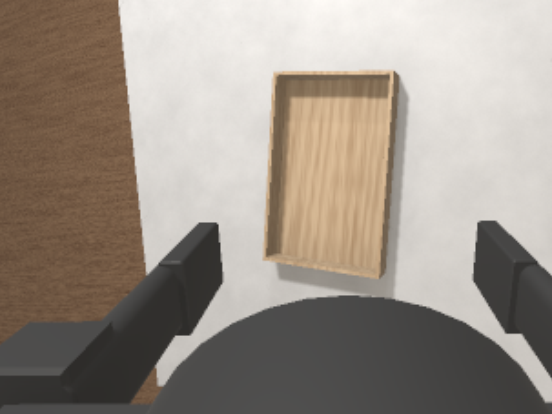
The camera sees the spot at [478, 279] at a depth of 14.5 cm.
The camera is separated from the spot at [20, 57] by 208.1 cm.
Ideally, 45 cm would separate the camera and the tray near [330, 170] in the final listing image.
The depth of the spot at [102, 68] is 183.6 cm.
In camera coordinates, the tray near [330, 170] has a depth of 47.1 cm.
